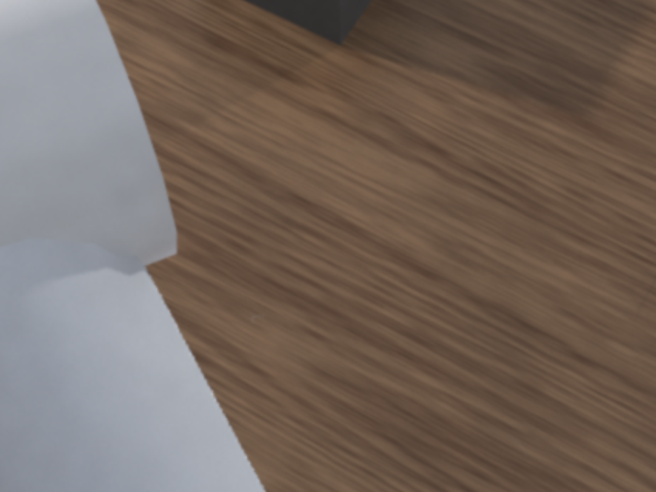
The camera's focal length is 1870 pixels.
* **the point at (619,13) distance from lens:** 102.2 centimetres
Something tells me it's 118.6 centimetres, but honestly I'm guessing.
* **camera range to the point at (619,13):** 102.2 centimetres
